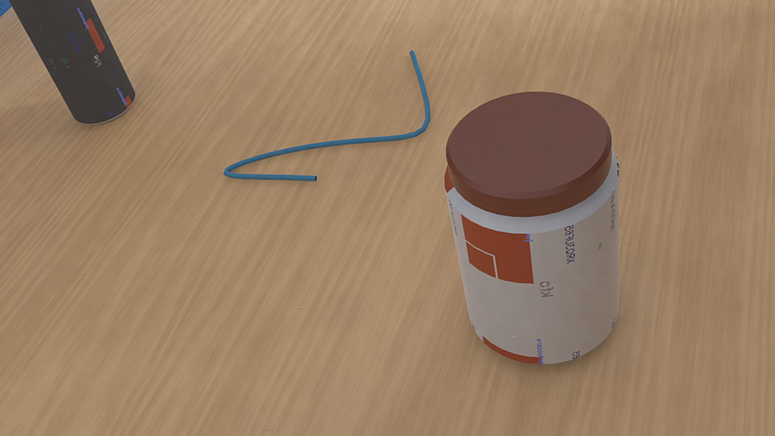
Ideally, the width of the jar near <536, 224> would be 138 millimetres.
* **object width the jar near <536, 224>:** 77 millimetres
